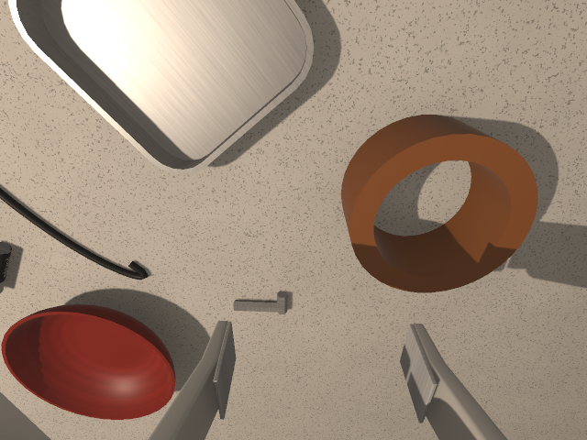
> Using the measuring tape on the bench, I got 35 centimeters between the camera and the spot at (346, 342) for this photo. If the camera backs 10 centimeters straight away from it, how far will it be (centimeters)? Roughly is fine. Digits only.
45
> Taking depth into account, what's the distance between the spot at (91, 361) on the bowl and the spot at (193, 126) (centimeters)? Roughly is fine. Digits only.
31
